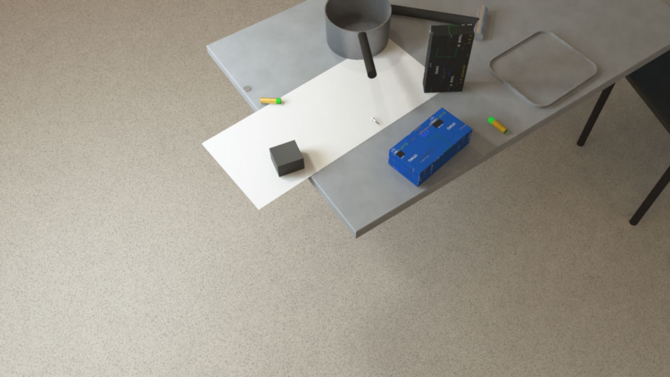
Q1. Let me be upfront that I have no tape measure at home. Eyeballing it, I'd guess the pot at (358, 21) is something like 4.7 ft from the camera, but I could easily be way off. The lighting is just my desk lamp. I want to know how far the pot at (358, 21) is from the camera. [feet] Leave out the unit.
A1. 5.5

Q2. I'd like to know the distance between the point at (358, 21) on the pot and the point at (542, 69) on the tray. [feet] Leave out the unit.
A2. 1.6

